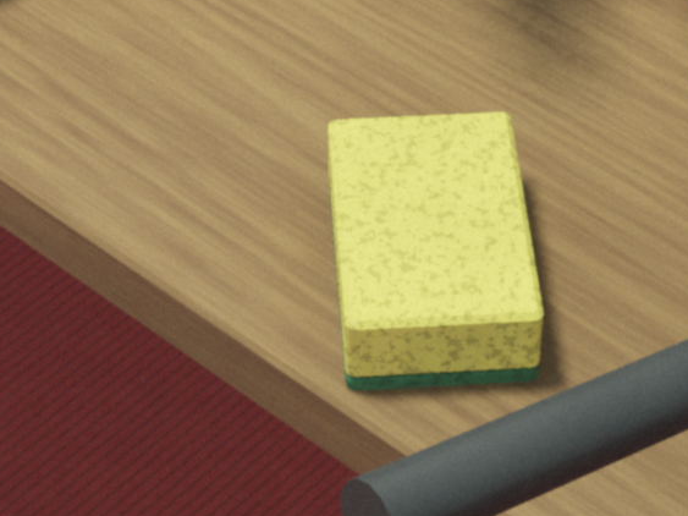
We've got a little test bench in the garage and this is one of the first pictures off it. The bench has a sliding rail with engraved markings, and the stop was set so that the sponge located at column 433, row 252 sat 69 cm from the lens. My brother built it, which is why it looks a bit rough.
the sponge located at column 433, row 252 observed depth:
69 cm
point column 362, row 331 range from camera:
67.2 cm
